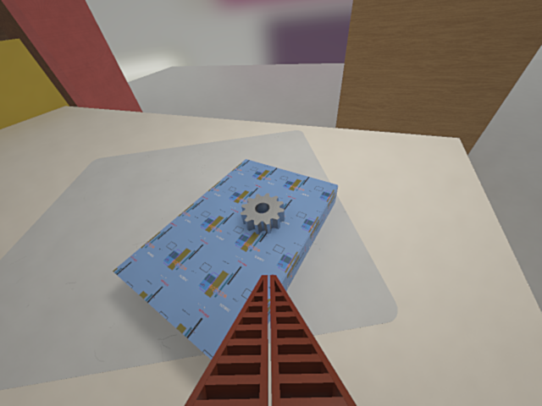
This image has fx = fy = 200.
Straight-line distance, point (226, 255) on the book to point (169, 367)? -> 0.098 meters
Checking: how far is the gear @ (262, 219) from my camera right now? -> 0.208 meters
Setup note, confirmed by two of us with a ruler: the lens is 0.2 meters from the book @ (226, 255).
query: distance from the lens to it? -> 0.2 meters
